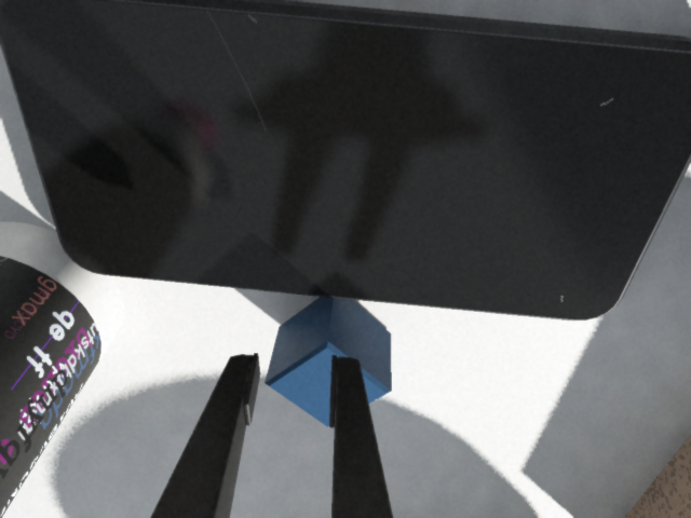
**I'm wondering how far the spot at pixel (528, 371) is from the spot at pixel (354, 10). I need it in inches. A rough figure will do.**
5 in

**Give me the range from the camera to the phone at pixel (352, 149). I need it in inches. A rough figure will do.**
4 in

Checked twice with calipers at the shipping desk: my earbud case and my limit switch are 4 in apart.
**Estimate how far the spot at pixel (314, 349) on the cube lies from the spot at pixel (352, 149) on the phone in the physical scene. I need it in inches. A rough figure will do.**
2 in

